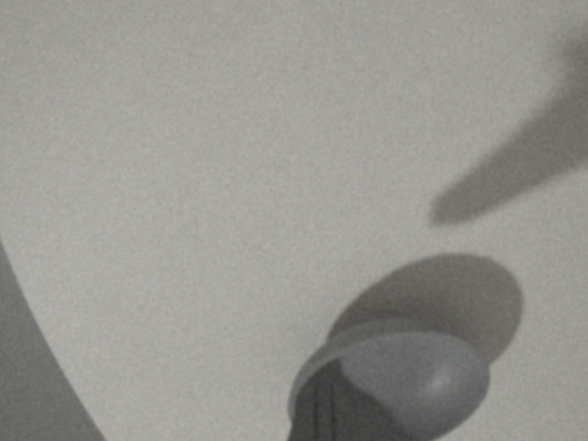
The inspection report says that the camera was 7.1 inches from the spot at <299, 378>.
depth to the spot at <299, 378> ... 7.1 inches
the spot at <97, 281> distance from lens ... 7.7 inches
